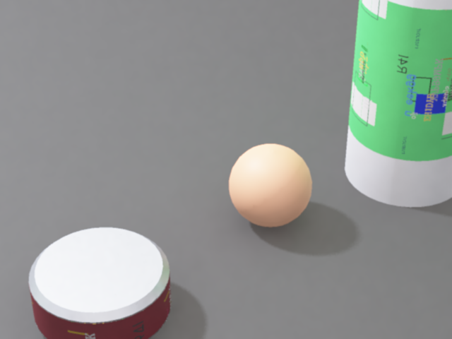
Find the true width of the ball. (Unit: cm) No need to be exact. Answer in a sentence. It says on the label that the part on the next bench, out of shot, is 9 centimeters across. Width-wise, the ball comes in at 6 centimeters.
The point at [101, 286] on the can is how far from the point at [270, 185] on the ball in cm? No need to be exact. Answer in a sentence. In the real scene, the point at [270, 185] on the ball and the point at [101, 286] on the can are separated by 13 centimeters, point to point.
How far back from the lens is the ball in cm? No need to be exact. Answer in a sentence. The ball has a depth from the camera of 65 centimeters.
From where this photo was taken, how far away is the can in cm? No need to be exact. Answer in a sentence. The can has a depth from the camera of 58 centimeters.
